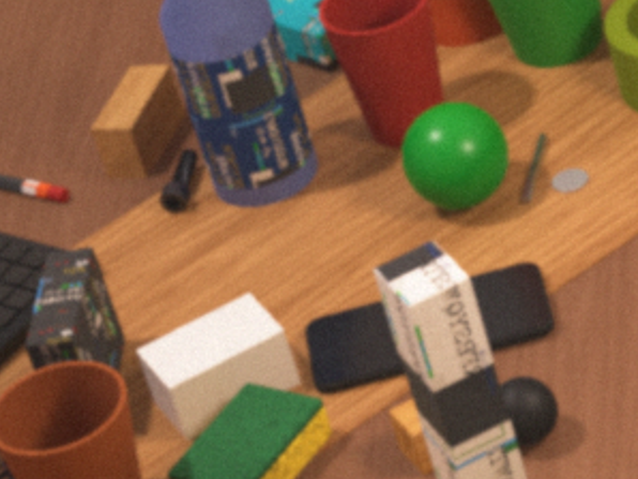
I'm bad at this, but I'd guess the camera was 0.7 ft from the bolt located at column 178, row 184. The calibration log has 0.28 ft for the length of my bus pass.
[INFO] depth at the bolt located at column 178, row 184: 8 ft
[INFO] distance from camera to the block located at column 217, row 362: 7.3 ft
